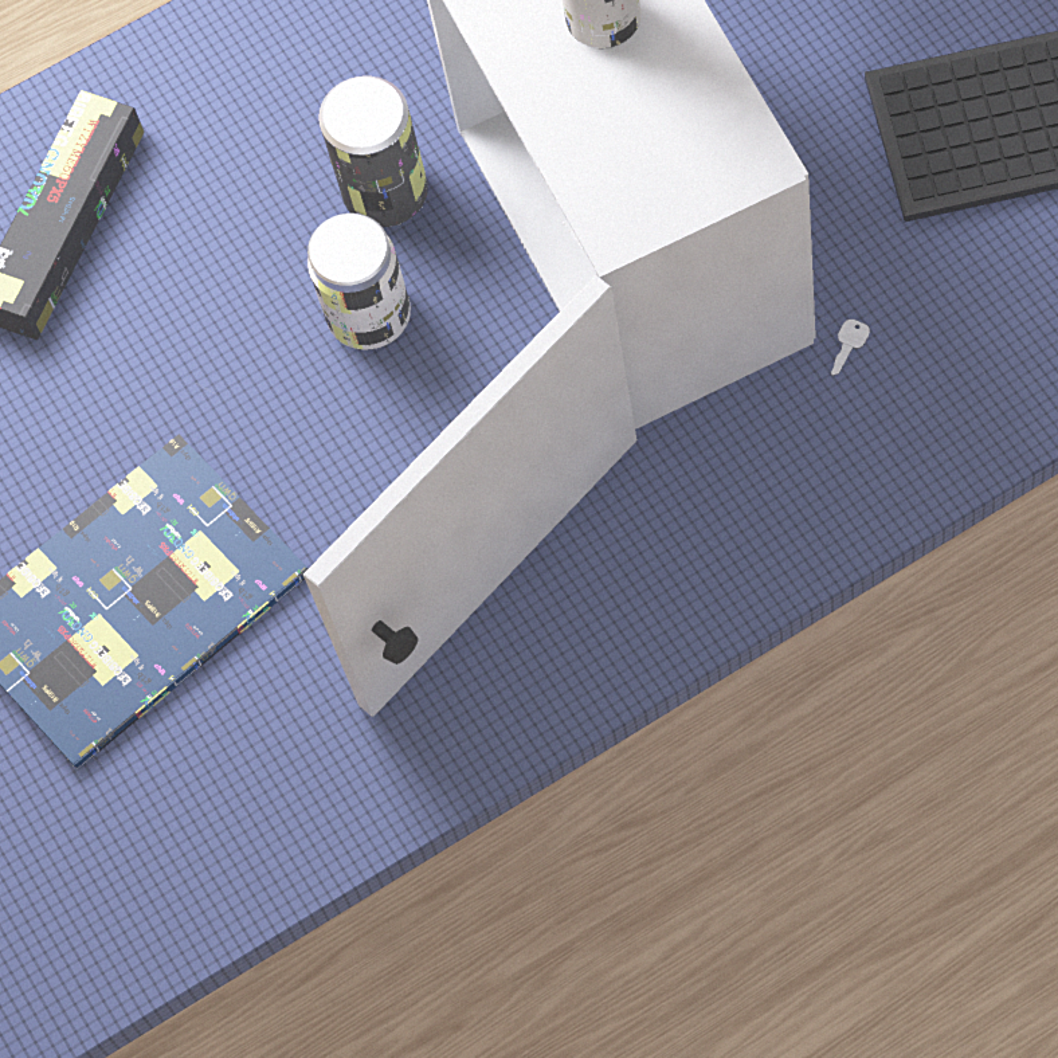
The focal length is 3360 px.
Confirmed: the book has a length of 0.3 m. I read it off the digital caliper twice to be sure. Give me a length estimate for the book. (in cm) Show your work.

Real size ≈ 30.0 cm (your figure)
There's nothing to calculate: the length is 30.0 cm.
